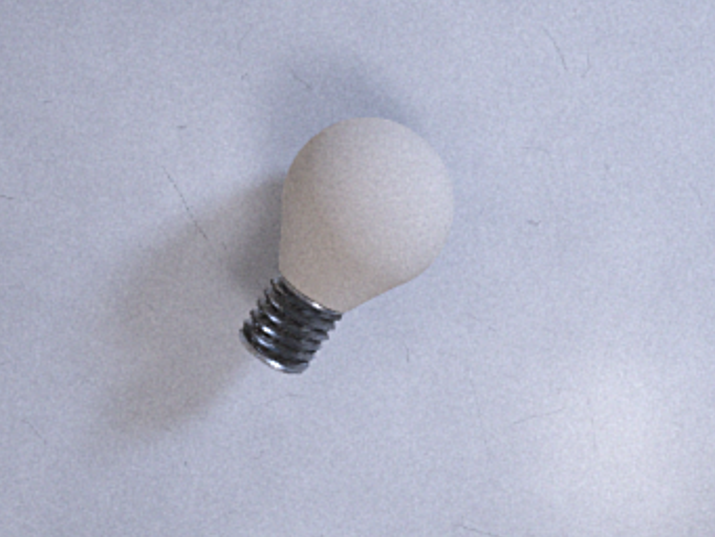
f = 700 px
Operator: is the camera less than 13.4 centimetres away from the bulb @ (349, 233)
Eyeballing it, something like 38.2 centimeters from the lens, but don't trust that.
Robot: No.
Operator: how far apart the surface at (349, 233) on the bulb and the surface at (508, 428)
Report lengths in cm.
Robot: 11.1 centimetres.
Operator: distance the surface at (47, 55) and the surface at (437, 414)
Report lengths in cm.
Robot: 18 centimetres.
